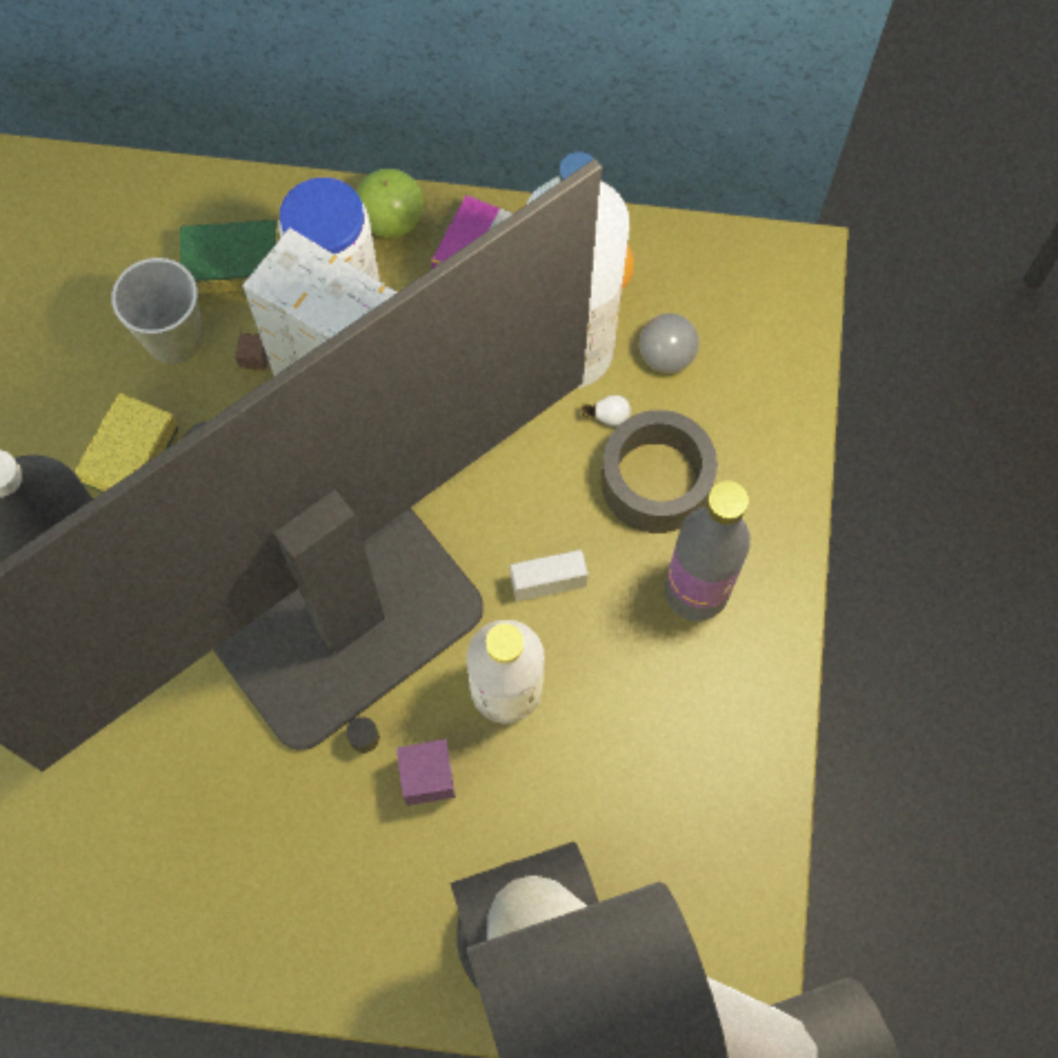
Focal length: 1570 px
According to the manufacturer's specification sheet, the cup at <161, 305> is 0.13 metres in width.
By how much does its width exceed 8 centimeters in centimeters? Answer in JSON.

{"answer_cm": 5}

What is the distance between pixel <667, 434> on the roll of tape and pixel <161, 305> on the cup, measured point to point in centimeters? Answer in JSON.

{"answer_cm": 68.9}

